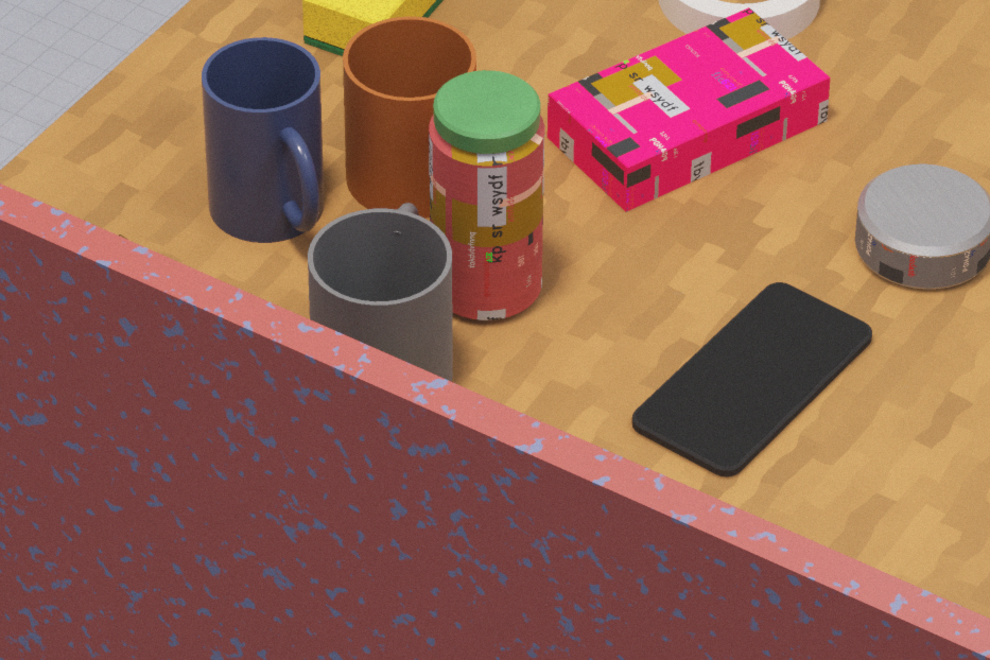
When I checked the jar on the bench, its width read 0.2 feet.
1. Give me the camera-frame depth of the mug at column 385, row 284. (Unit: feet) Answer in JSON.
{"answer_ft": 7.1}
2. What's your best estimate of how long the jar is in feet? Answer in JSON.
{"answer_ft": 0.5}
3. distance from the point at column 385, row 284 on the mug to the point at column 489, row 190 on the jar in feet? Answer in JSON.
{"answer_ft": 0.3}
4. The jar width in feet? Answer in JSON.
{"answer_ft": 0.2}
